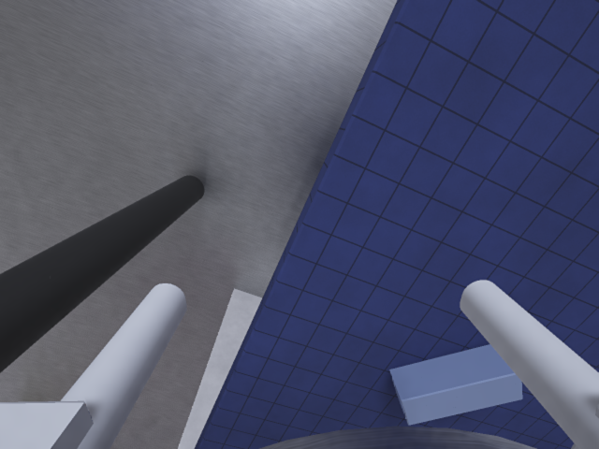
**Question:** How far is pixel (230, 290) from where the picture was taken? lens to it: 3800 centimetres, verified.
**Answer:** It looks closer to 104.8 centimetres, so I'd double-check that 3800 centimetres.

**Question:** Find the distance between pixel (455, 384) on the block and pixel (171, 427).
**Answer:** 160.9 centimetres

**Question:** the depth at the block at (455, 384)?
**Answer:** 22.7 centimetres

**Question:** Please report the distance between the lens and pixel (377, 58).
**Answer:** 16.6 centimetres

